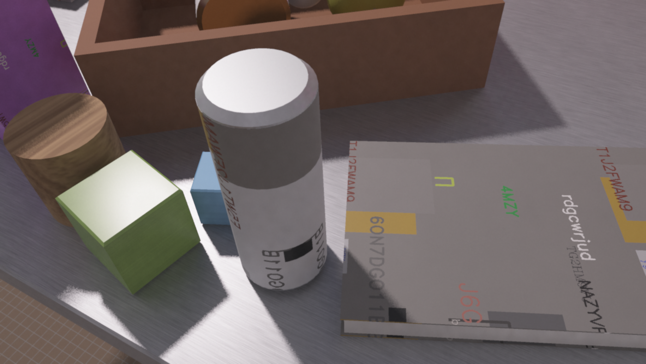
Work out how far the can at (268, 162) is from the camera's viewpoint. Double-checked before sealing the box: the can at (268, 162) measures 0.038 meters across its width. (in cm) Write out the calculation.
Actual size = 3.8 cm (given)
Edge pixels: (219, 183), (321, 154)
Apparent size = √((321 − 219)² + (183 − 154)²) = 106 px
Focal length ≈ 510 px
Depth = focal length × actual size / apparent size = 510 × 3.8 / 106 = 18.3 cm
